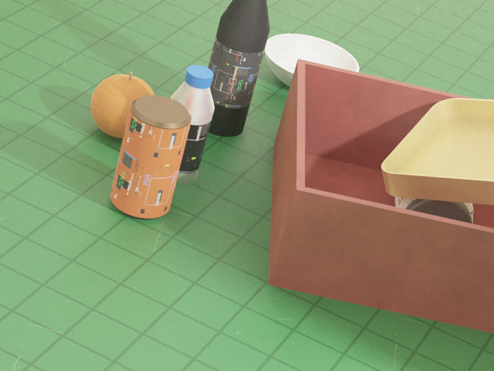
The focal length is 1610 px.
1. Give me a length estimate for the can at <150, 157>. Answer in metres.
0.13 m
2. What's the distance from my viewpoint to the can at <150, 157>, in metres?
1.69 m
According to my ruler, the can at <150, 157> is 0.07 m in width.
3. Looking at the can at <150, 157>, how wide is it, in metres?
0.07 m
